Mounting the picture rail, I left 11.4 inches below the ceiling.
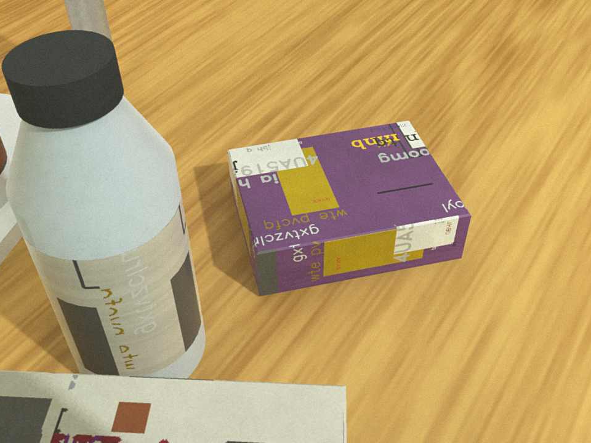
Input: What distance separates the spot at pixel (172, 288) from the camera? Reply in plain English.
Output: Close to 8.5 inches.
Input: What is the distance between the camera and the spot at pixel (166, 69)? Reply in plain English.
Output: The spot at pixel (166, 69) sits about 16.5 inches away.
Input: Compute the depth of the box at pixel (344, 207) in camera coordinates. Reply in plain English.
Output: The camera is 11 inches from the box at pixel (344, 207).
